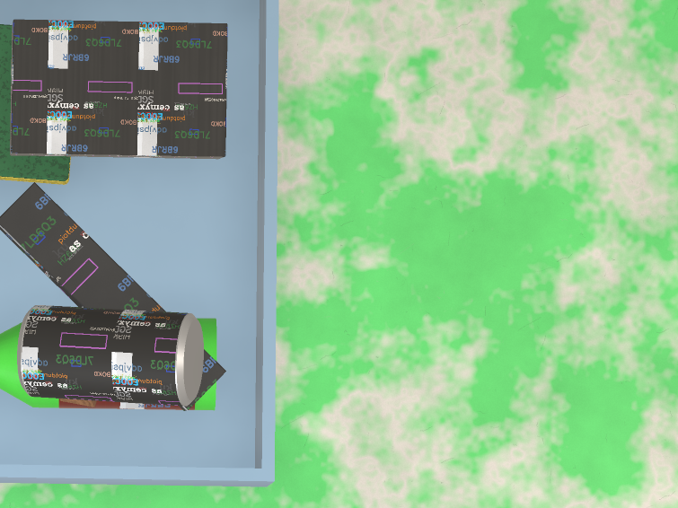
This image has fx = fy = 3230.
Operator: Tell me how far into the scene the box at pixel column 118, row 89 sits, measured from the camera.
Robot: Around 2.36 meters.
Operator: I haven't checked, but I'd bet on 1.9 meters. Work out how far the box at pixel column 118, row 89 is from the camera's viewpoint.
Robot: Its depth is about 2.36 meters.
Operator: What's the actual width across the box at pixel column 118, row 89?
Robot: Around 0.1 meters, I'd say.
